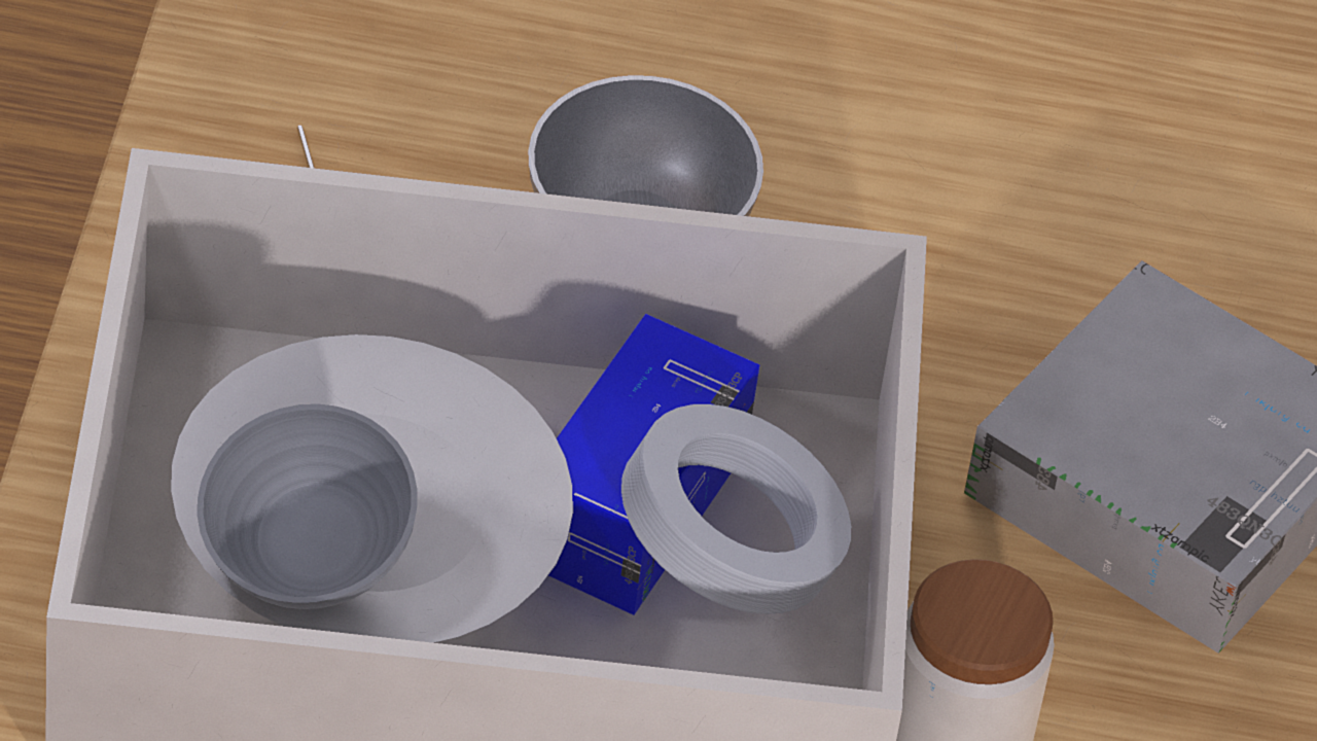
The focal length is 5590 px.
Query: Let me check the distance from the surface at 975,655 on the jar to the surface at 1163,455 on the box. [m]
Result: 0.2 meters
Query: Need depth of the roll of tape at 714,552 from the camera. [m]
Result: 2.67 meters
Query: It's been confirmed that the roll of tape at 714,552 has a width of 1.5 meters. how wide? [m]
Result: I think there's been a mix-up: it looks like 0.11 meters, not 1.5 meters.
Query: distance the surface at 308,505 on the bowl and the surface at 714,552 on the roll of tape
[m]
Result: 0.2 meters
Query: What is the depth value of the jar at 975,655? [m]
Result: 2.66 meters
